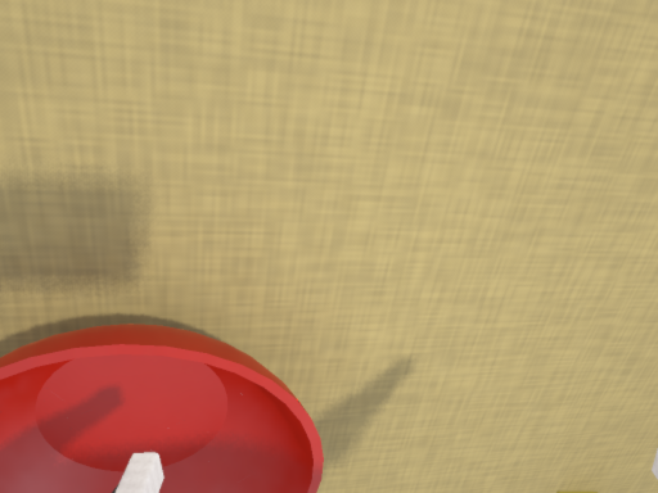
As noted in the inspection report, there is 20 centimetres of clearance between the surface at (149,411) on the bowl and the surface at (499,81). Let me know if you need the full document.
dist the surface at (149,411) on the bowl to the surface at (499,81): 20 centimetres.
